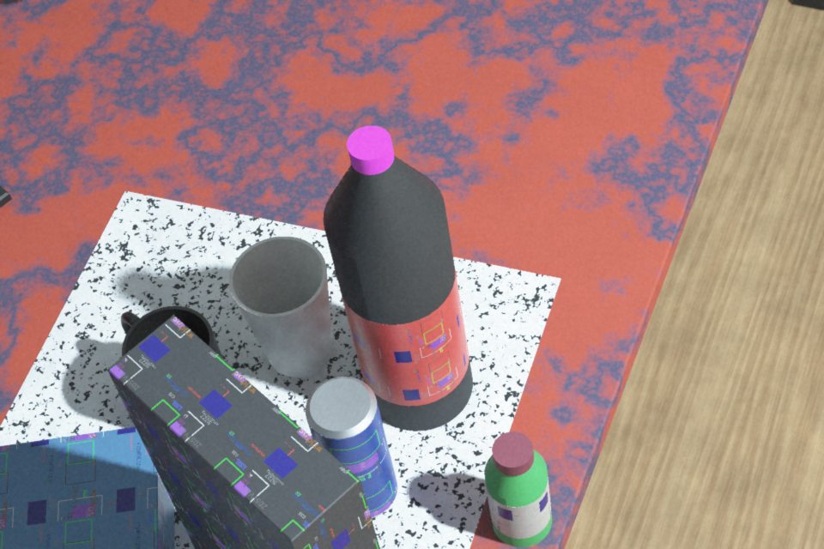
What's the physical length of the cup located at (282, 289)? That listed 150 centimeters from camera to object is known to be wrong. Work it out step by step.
Depth ~ 136.9 cm
Opposite edges: (274, 237), (285, 375)
Size in the image = sqrt((285 - 274)**2 + (375 - 237)**2) = 138 px
Focal length ~ 1670 px
Physical size = depth * size in the image / focal length = 136.9 * 138 / 1670 = 11.3 cm
